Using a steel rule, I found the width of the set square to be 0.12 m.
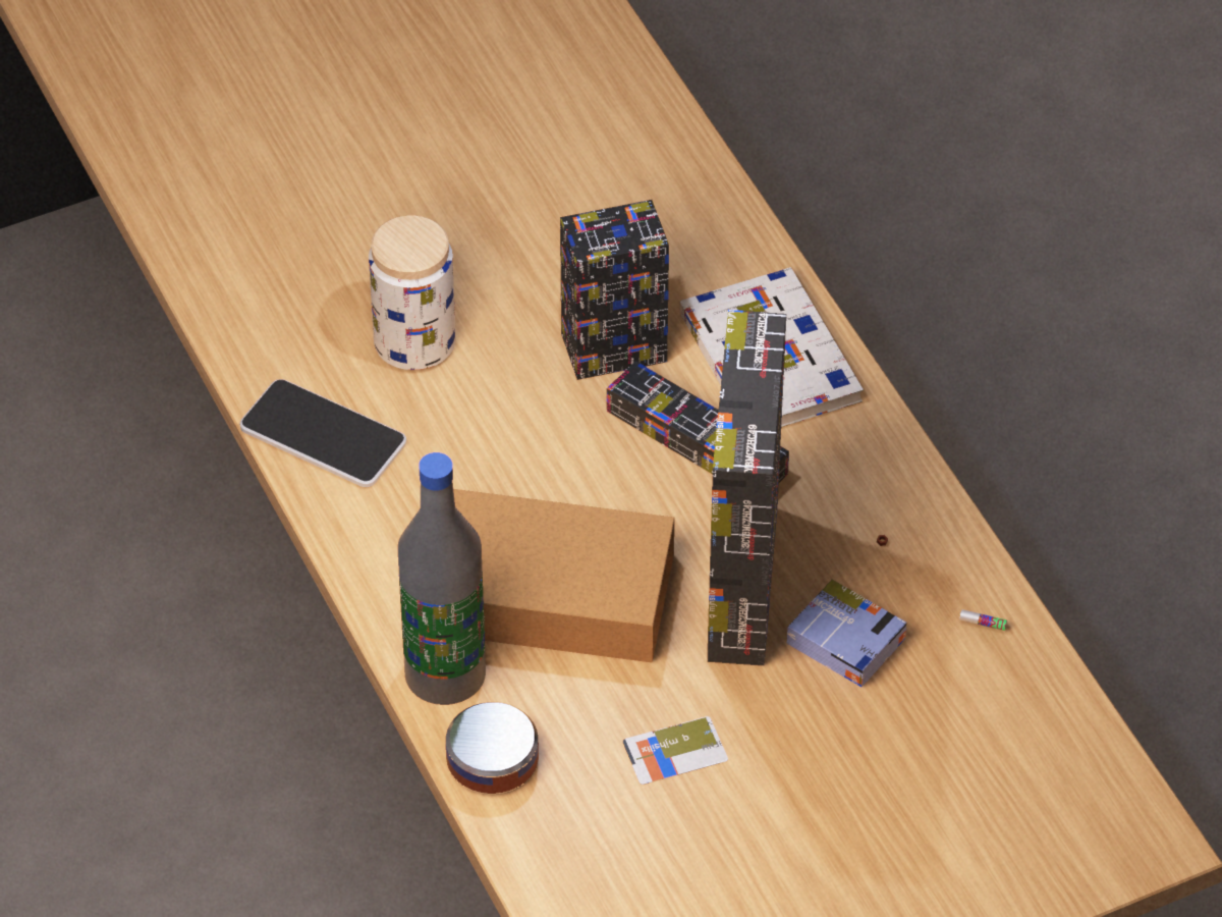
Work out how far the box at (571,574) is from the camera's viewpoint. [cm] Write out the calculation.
Actual span: about 17.4 cm
Endpoints: (482, 566), (666, 590)
Span in the image = sqrt((666 - 482)^2 + (590 - 566)^2) = 186 px
Focal length: about 4390 px
Distance from the camera = focal length * actual span / span in the image = 4390 * 17.4 / 186 = 410.7 cm
